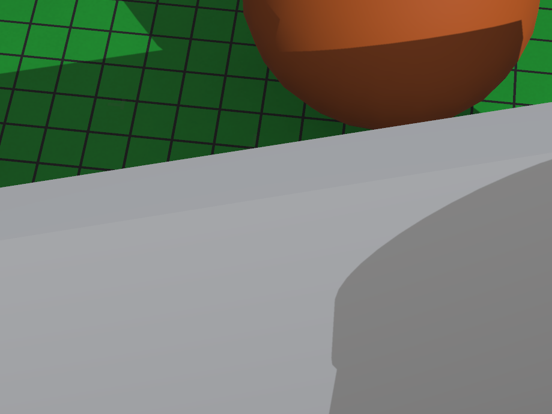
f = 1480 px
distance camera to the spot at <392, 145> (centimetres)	18.9
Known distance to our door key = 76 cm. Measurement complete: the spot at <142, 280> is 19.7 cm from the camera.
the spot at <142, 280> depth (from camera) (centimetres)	19.7
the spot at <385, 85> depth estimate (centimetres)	29.7
